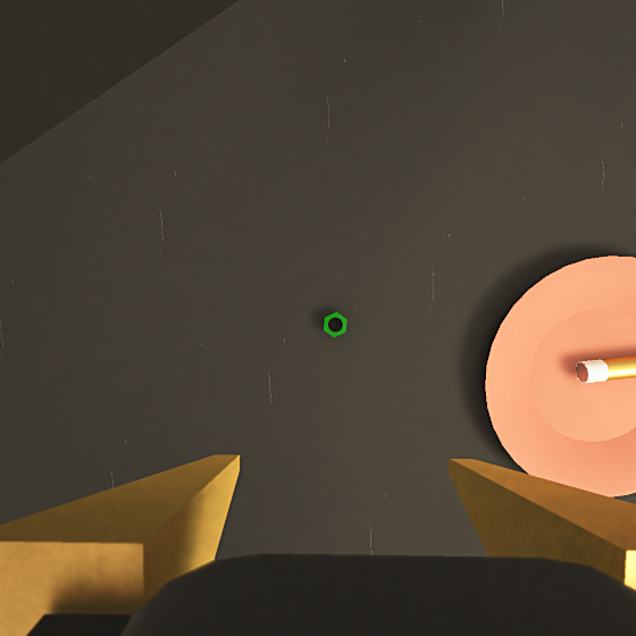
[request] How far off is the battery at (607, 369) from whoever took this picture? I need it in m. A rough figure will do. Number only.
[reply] 0.35
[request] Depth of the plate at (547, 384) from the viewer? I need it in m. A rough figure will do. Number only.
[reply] 0.37
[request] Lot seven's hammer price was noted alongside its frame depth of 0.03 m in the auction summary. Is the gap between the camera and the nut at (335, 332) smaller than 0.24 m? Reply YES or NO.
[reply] NO.
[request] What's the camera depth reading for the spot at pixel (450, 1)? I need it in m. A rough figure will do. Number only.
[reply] 0.34
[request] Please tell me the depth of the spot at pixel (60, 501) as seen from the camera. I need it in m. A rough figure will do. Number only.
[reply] 0.38
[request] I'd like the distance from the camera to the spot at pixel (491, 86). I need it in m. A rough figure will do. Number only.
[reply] 0.35
